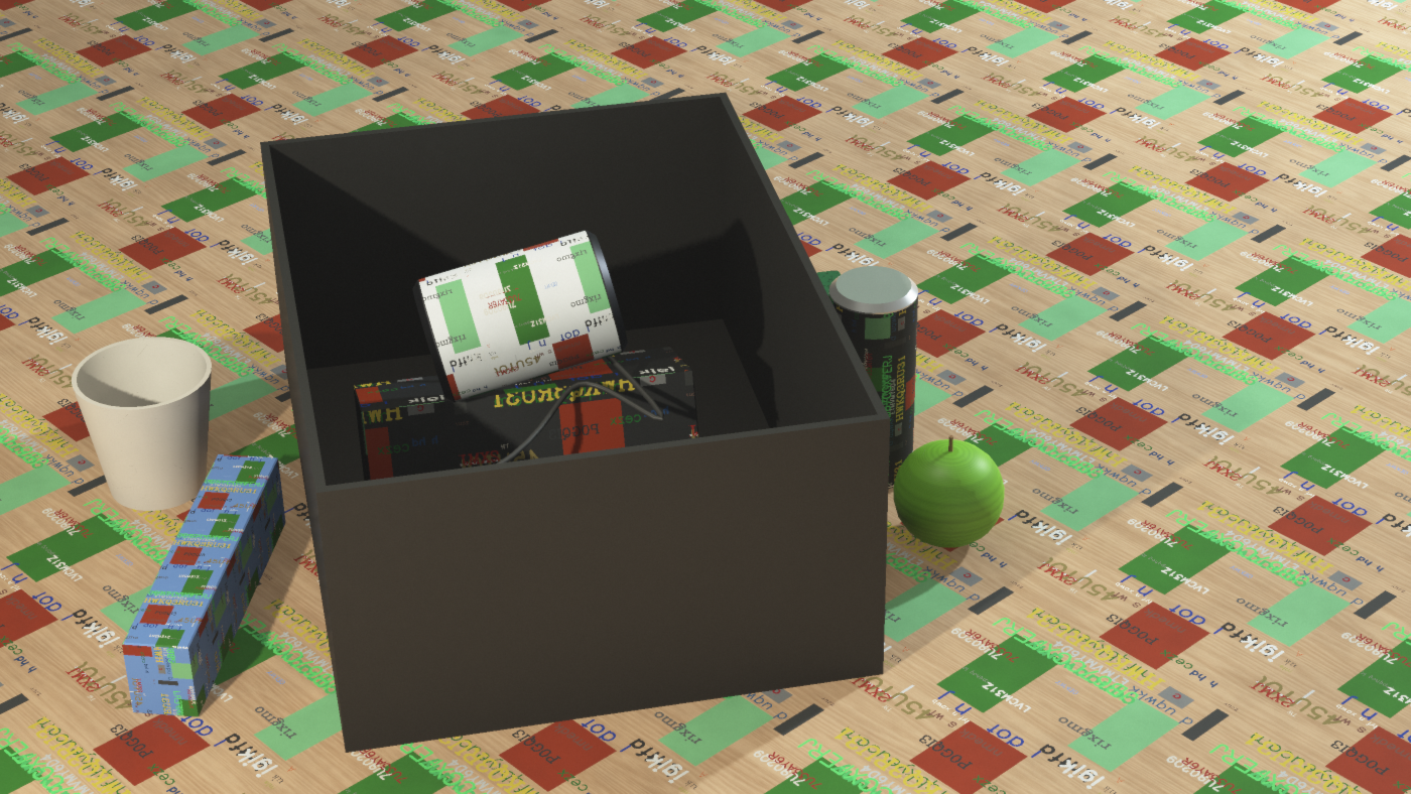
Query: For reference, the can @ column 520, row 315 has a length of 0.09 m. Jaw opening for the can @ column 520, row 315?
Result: 0.06 m
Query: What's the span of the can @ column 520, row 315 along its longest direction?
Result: 0.09 m
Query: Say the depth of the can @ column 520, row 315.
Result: 1.25 m
